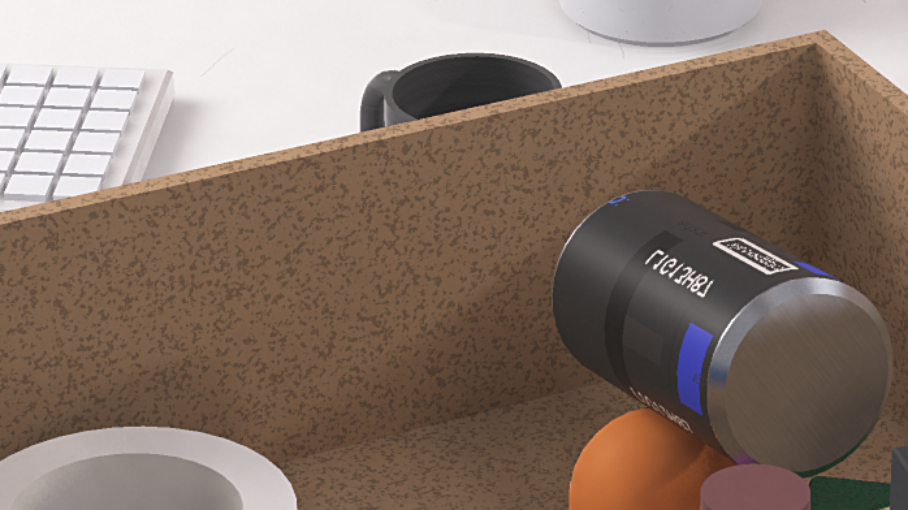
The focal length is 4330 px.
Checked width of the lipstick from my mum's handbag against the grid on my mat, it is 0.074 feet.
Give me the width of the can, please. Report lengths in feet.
0.2

